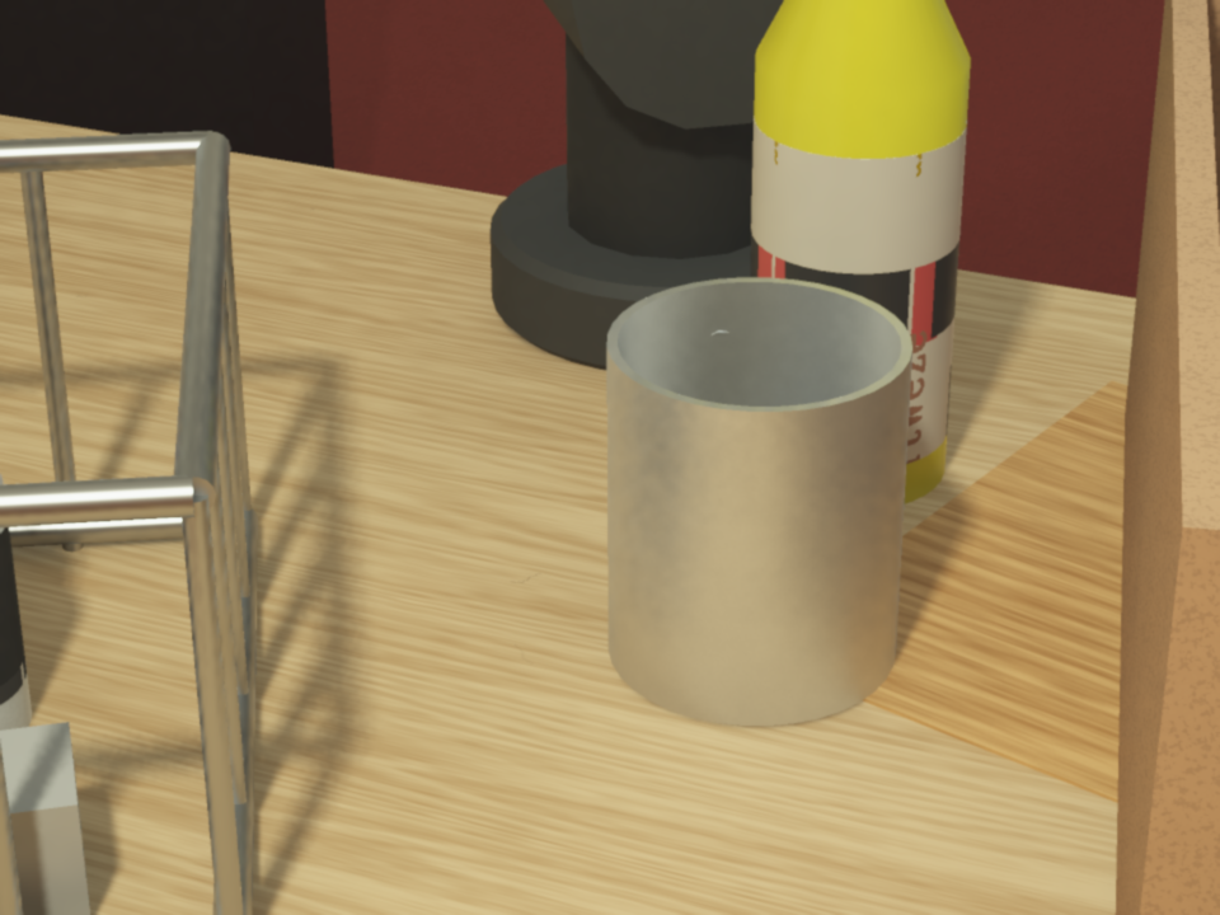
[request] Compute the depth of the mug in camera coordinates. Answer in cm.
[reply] Roughly 74.7 cm from the viewpoint.
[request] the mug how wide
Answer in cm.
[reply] roughly 8.4 cm
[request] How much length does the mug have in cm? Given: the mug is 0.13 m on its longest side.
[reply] 13 cm.
